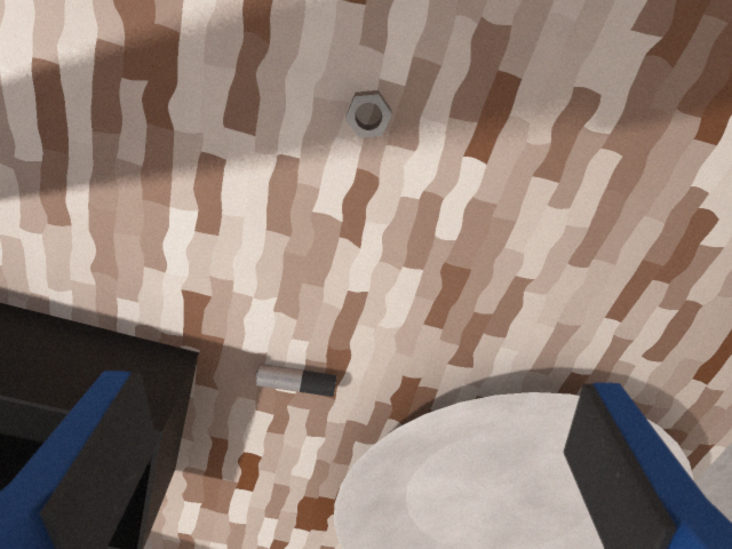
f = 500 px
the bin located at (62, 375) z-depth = 276 millimetres
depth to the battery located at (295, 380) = 318 millimetres
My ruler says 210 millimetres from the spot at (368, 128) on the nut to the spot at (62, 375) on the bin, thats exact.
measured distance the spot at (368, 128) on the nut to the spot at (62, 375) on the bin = 210 millimetres
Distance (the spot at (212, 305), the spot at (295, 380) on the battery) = 69 millimetres
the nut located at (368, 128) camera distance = 238 millimetres
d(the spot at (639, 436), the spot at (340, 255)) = 206 millimetres
